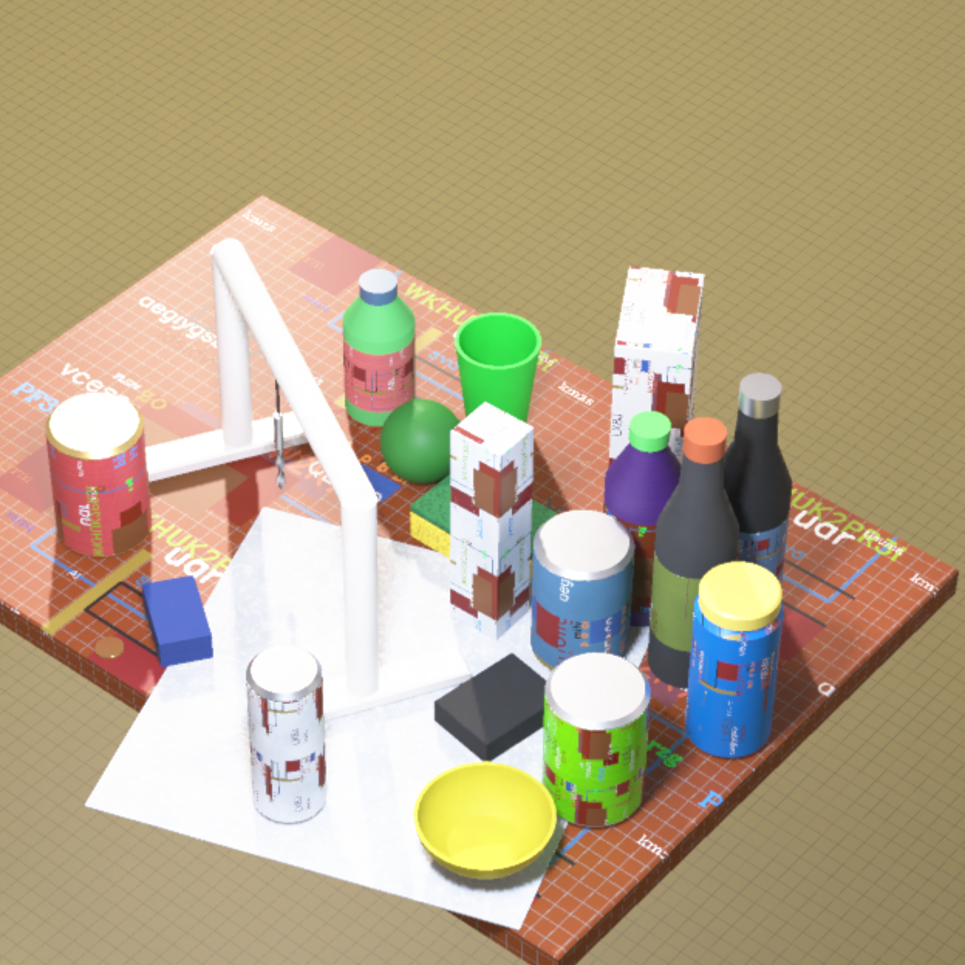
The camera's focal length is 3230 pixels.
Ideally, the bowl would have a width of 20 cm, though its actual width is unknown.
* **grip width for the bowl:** 10 cm
